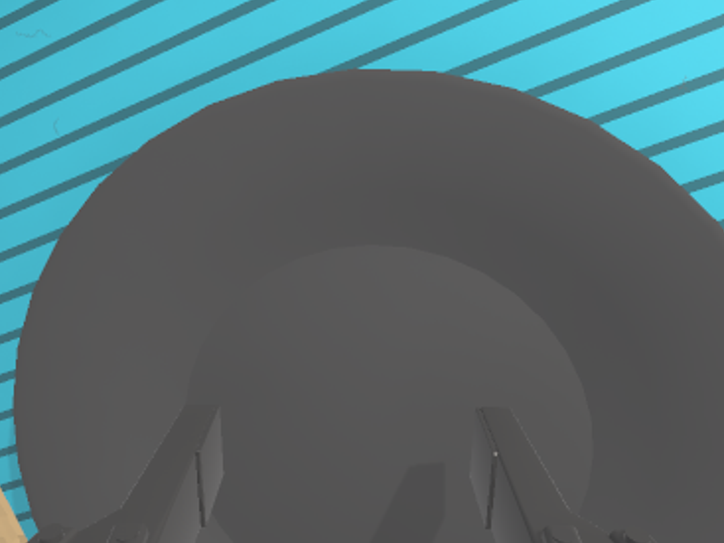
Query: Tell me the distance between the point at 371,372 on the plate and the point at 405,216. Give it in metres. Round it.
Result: 0.06 m
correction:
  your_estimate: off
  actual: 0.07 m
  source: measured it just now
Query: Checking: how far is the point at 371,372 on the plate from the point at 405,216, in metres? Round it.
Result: 0.07 m
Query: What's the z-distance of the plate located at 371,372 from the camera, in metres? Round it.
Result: 0.25 m
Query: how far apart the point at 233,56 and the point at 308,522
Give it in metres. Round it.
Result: 0.21 m
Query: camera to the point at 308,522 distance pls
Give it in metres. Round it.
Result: 0.27 m
